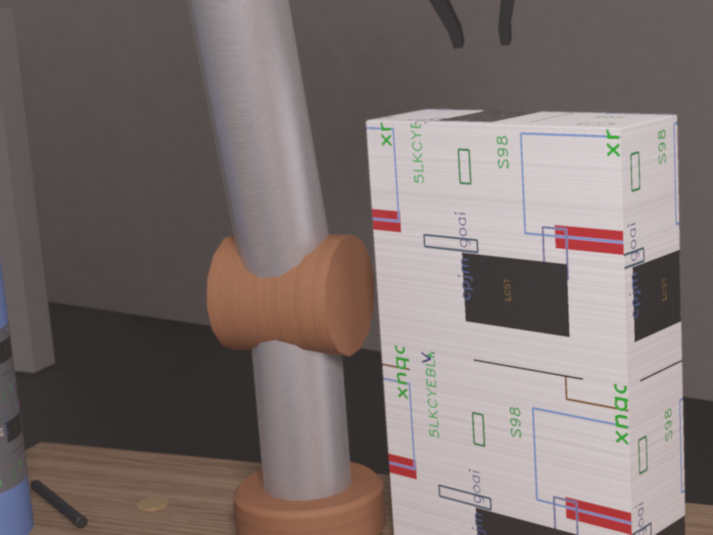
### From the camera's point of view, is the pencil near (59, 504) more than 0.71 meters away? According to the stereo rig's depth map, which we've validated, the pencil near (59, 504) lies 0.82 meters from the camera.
yep

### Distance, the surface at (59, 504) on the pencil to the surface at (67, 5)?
~2.752 meters

